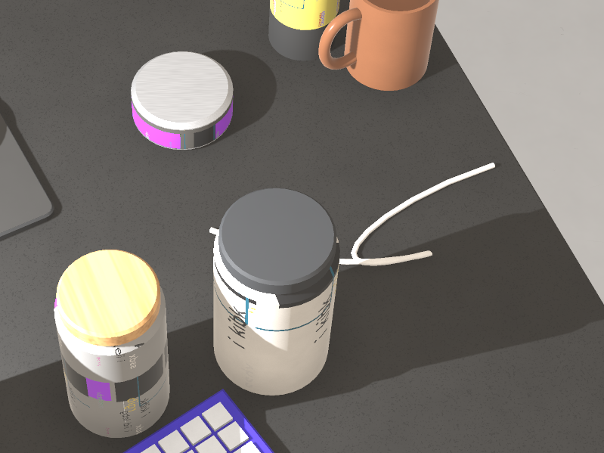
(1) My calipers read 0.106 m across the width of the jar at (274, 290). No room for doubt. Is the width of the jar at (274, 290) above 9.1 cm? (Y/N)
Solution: Y
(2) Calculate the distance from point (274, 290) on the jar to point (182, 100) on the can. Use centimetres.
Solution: approximately 36 cm
